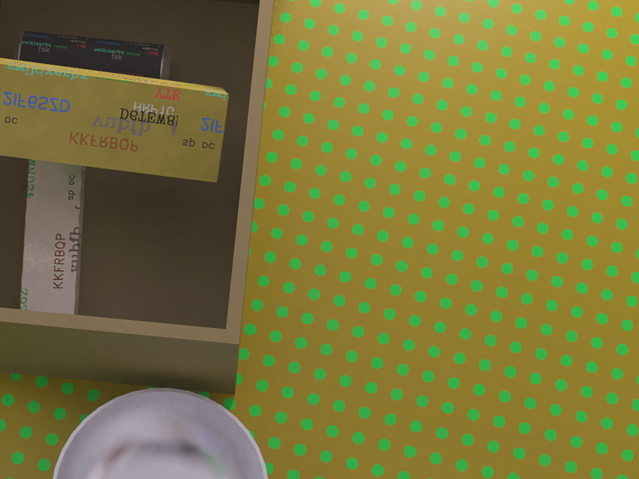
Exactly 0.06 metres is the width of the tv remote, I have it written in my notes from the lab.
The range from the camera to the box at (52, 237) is 1.51 metres.
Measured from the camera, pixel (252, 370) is 1.53 metres away.
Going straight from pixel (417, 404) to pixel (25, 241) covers 0.37 metres.
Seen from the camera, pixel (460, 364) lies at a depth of 1.54 metres.
